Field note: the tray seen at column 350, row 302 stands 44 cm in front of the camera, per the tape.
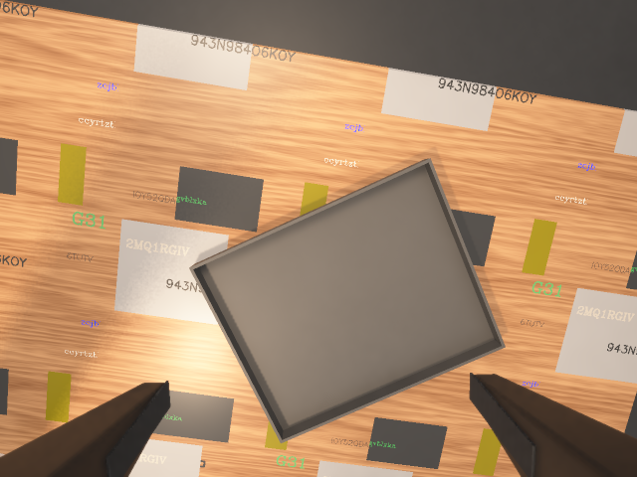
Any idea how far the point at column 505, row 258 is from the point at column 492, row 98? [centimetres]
I get 17.9 centimeters.

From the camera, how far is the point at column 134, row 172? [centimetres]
41.5 centimeters from the camera.

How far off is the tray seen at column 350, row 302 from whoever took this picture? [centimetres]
That's 44 centimeters.

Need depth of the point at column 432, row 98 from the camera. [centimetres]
It's 41.1 centimeters away.

